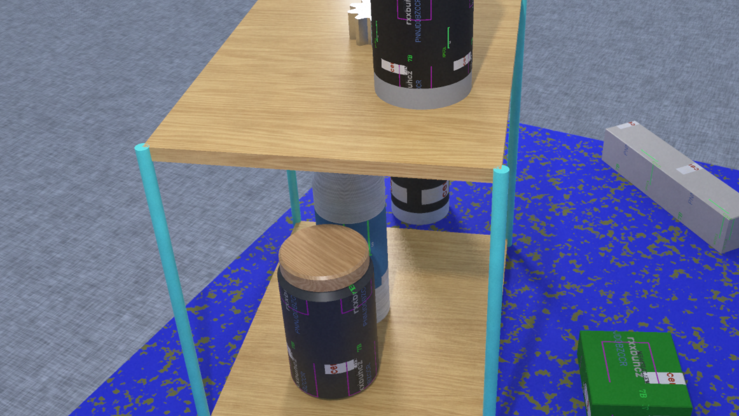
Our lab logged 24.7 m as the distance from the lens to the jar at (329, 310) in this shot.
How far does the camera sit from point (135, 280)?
Maybe 82.4 inches.
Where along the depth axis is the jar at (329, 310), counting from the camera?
Roughly 24.7 inches. The 24.7 m figure must have the wrong number or unit.
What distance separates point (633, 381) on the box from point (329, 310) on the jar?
Around 9.7 inches.
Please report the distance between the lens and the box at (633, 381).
Close to 26.1 inches.
